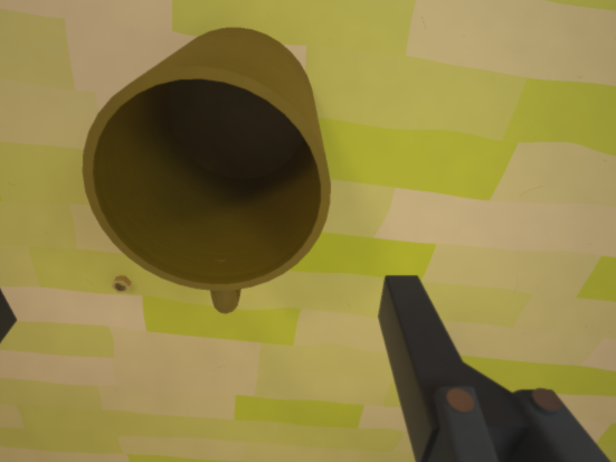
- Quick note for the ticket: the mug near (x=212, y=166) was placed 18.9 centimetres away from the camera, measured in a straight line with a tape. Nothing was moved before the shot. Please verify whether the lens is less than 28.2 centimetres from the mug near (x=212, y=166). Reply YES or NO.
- YES
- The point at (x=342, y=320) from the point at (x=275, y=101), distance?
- ~17.6 centimetres
